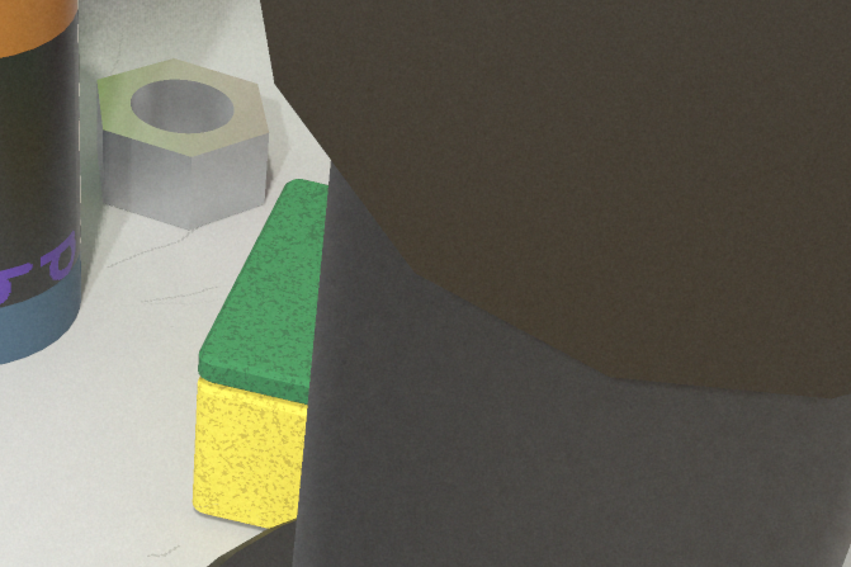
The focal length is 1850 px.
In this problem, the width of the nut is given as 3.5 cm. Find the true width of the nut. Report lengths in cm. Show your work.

Physical size ~ 3.5 cm (your figure)
No estimate is needed, so the answer is 3.5 cm.
